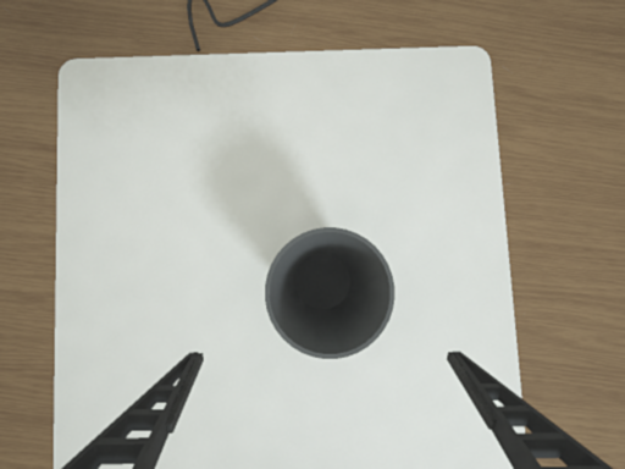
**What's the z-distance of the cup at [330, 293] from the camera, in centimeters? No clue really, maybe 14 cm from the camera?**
28 cm

